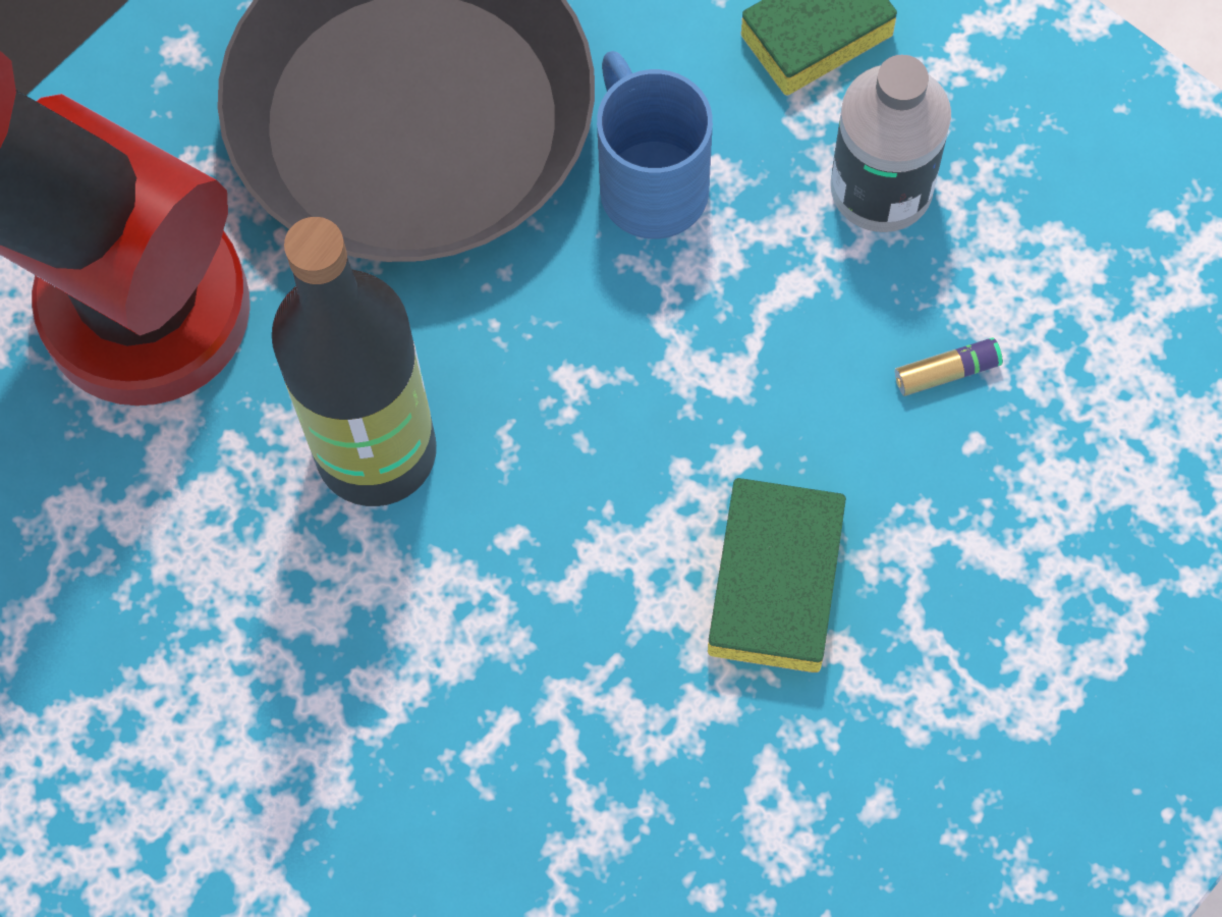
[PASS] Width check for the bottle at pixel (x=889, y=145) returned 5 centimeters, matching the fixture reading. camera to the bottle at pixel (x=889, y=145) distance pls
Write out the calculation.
Actual size ≈ 5.0 cm, as given
Endpoints: (838, 131), (942, 155)
Size in the image = √((942 − 838)² + (155 − 131)²) = 107 px
Focal length ≈ 2490 px
Depth = focal length × actual size / size in the image = 2490 × 5.0 / 107 = 116.4 cm
